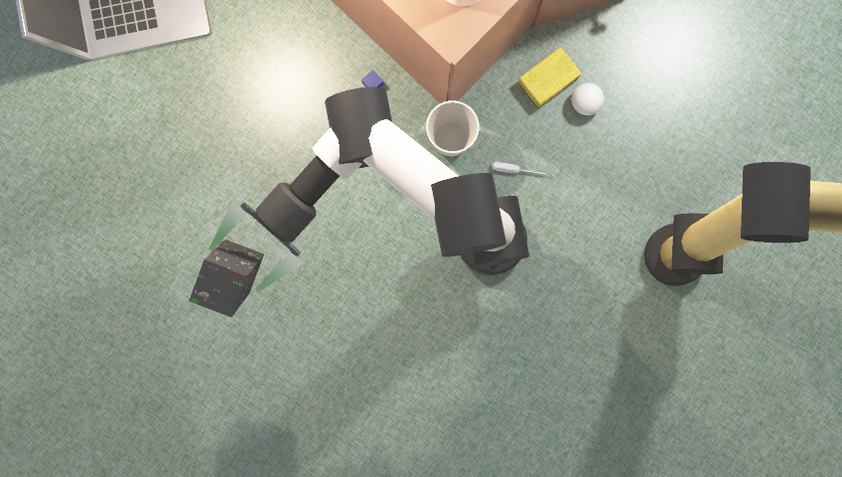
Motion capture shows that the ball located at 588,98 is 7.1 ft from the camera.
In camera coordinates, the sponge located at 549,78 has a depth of 7.2 ft.
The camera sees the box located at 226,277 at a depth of 5.9 ft.
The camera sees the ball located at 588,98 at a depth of 7.1 ft.
